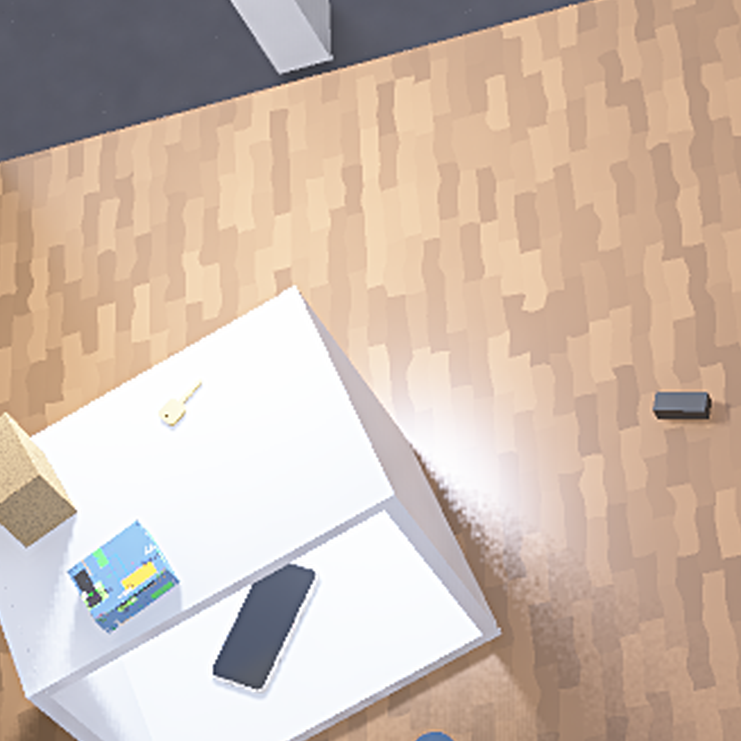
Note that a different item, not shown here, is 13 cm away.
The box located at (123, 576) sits 230 cm from the camera.
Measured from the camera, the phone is 259 cm away.
